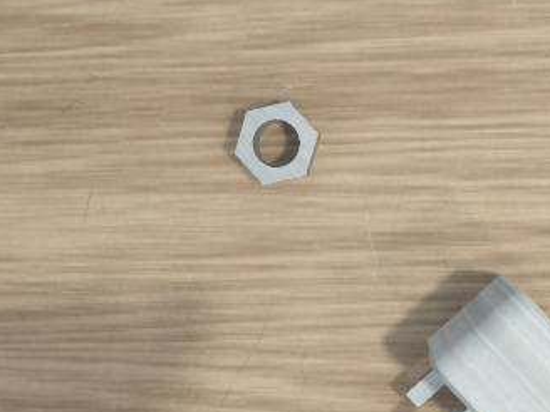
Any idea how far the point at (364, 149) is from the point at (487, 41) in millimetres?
56 millimetres.

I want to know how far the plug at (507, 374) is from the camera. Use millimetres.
218 millimetres.

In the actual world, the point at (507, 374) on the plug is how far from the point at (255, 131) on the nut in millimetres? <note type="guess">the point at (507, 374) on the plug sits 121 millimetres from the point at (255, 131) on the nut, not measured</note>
115 millimetres.

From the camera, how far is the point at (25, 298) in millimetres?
284 millimetres.

